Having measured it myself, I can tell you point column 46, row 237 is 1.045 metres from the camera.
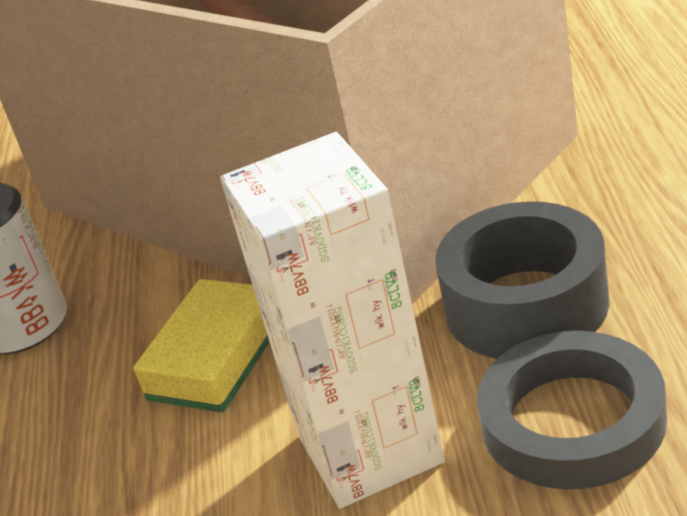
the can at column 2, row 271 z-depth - 0.88 metres
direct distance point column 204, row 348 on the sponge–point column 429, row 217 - 0.18 metres
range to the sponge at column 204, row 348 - 0.833 metres
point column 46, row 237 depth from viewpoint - 1.045 metres
